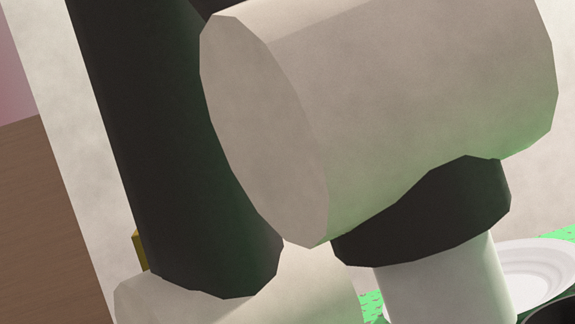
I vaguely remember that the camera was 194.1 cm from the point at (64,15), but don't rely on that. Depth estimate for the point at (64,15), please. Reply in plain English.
It's 189.6 cm away.

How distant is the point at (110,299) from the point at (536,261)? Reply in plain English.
The distance is about 56.6 cm.

